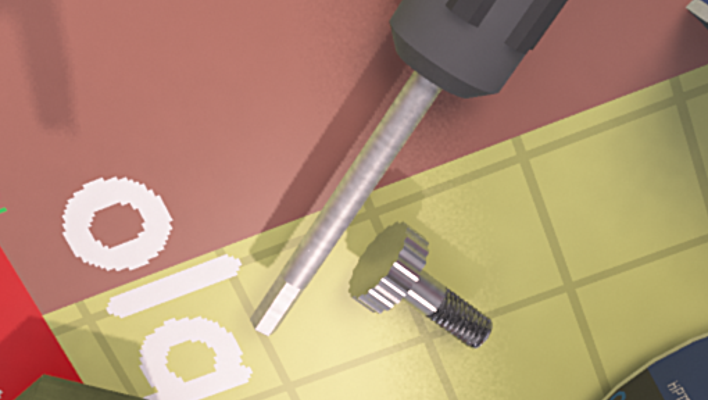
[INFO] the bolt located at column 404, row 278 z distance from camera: 15 centimetres
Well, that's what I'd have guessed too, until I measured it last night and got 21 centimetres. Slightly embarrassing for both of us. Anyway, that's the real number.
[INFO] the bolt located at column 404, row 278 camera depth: 21 centimetres
